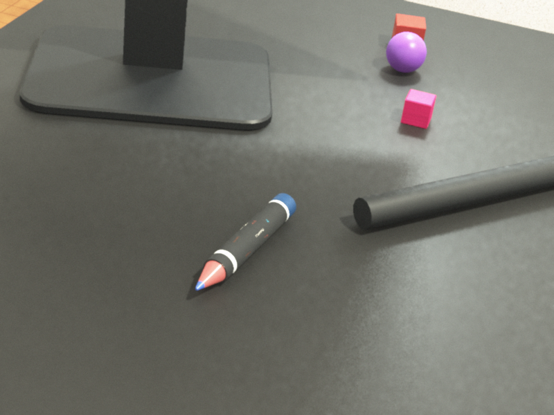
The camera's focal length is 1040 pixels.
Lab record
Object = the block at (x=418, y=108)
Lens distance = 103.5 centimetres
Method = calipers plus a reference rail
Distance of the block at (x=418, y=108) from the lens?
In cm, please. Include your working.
Distance: about 103.5 cm (your figure)
No estimate is needed, so the answer is 103.5 cm.
